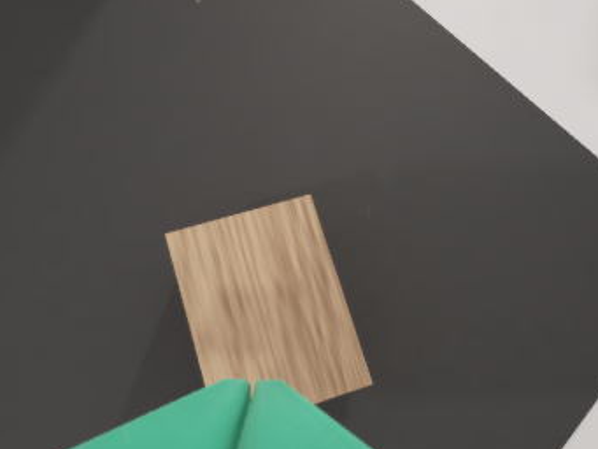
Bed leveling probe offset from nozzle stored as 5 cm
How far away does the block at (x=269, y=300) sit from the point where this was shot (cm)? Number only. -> 13.7
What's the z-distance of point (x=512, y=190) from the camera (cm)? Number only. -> 18.3
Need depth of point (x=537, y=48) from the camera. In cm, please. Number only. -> 19.9
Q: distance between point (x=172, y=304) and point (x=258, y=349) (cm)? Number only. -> 4.3
